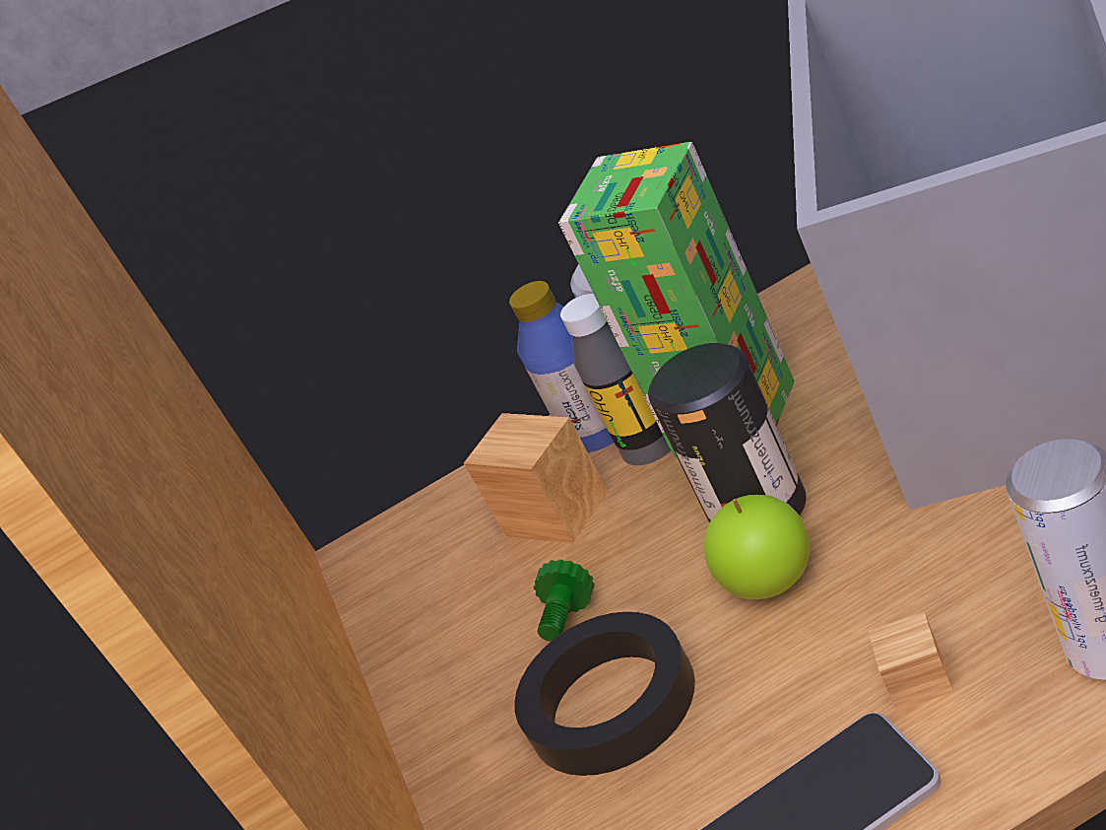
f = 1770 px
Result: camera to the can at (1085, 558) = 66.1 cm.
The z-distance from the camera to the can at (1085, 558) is 66.1 cm.
